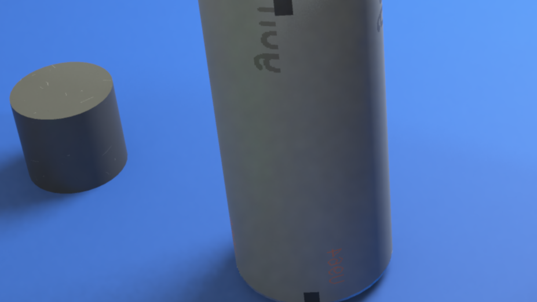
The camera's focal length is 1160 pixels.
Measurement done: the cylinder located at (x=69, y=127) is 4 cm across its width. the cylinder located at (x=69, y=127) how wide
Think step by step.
Real span ≈ 4.0 cm (from the question)
So the width is 4.0 cm.
